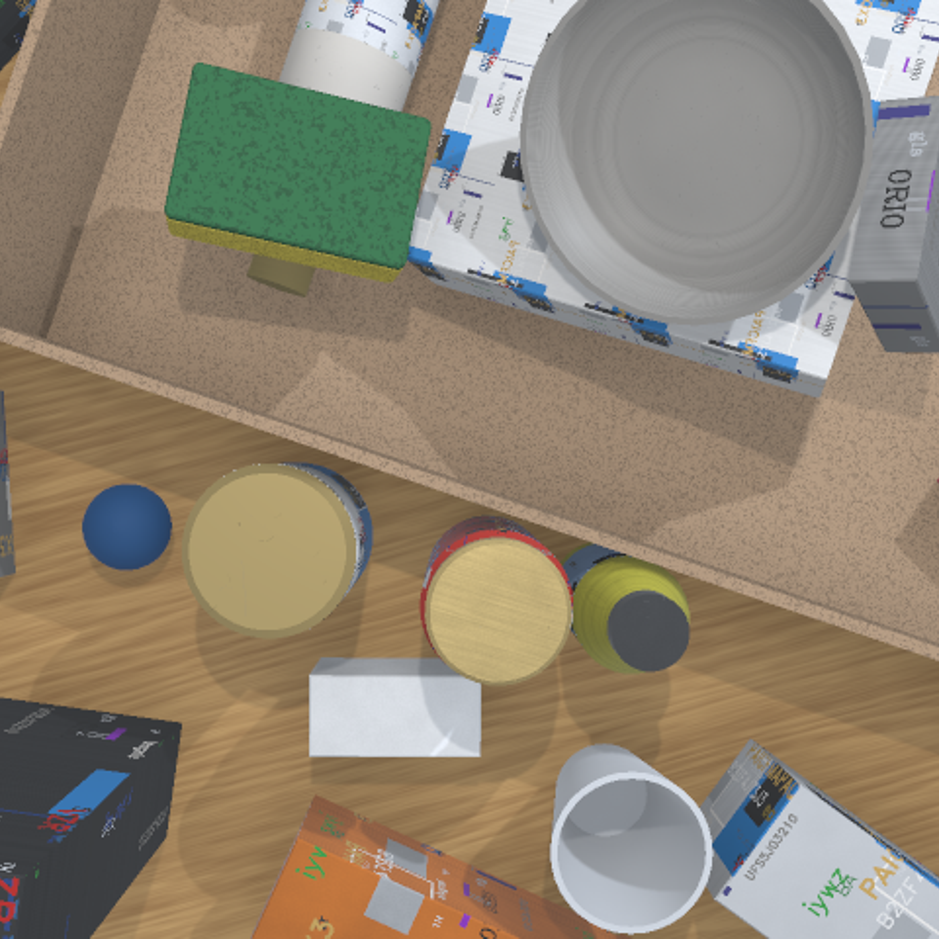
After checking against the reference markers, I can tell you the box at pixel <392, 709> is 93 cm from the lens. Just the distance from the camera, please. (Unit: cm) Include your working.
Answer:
Distance = 93.0 cm (given)
No estimate is needed, so the answer is 93.0 cm.
